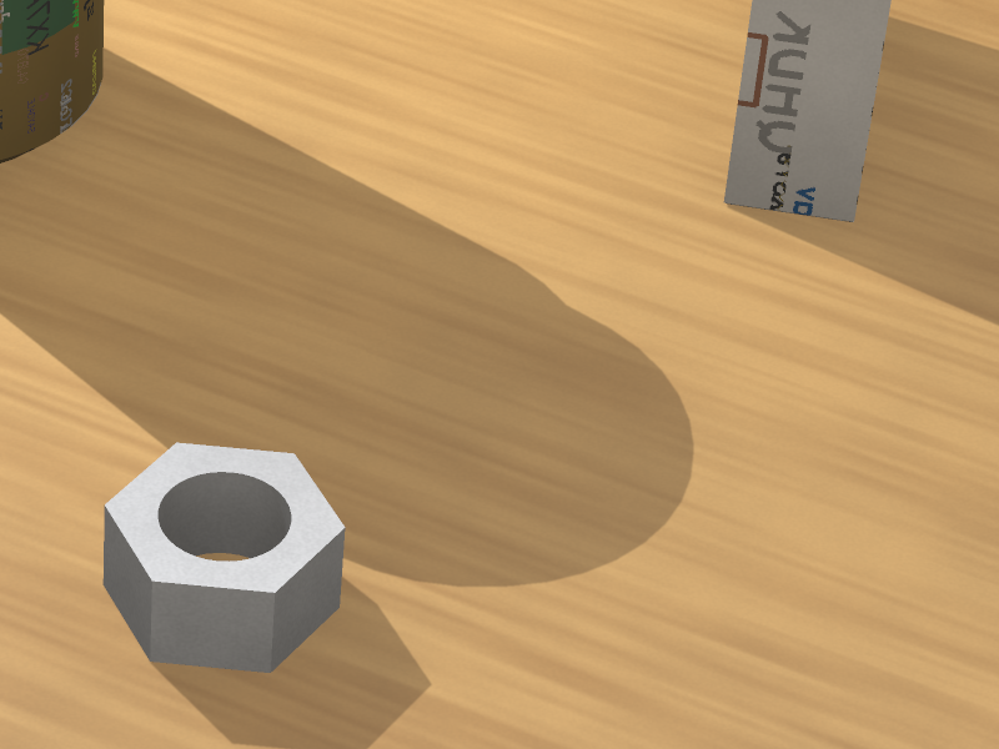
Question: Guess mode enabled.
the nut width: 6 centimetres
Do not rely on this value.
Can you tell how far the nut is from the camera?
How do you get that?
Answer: True size ~ 4.4 cm
Endpoints: (104, 546), (341, 568)
Apparent size = sqrt((341 - 104)**2 + (568 - 546)**2) = 238 px
Focal length ~ 4060 px
Depth = focal length * true size / apparent size = 4060 * 4.4 / 238 = 75.1 cm
